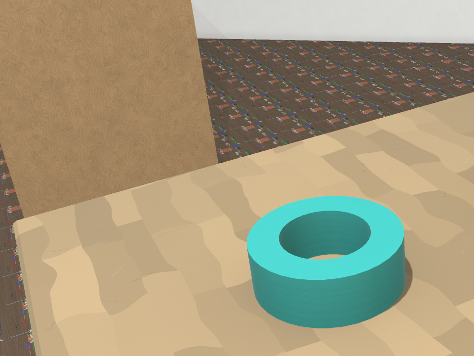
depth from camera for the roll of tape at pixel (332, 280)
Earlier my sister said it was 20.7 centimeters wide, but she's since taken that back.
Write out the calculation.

Actual span ≈ 5.2 cm
Edges: (250, 266), (404, 257)
Apparent span = sqrt((404 - 250)^2 + (266 - 257)^2) = 154 px
Focal length ≈ 690 px
Depth = focal length * actual span / apparent span = 690 * 5.2 / 154 = 23.3 cm
